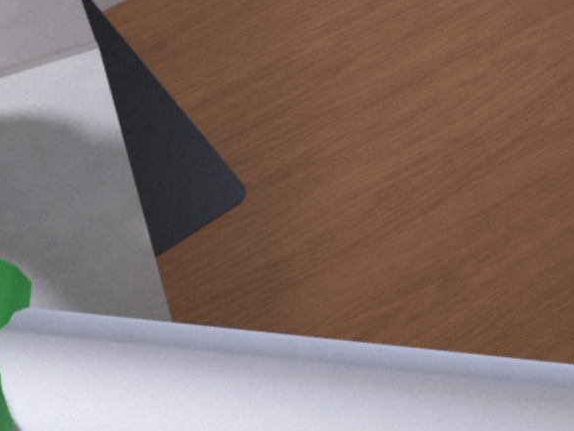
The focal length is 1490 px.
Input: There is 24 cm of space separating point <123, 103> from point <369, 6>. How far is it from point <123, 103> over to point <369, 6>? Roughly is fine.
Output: 24 cm
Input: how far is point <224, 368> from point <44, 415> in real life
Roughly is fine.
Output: About 9 cm
